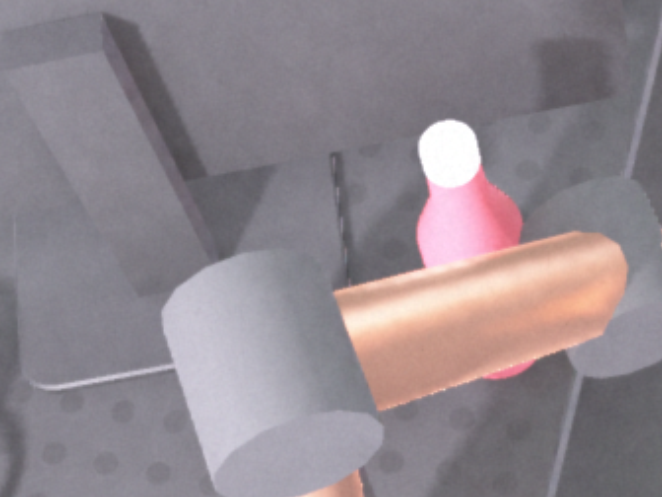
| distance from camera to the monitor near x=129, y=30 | 112.8 centimeters |
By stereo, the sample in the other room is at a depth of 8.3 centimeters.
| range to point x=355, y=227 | 134.2 centimeters |
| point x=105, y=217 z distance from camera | 124.5 centimeters |
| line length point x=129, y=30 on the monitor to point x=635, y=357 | 32.8 centimeters |
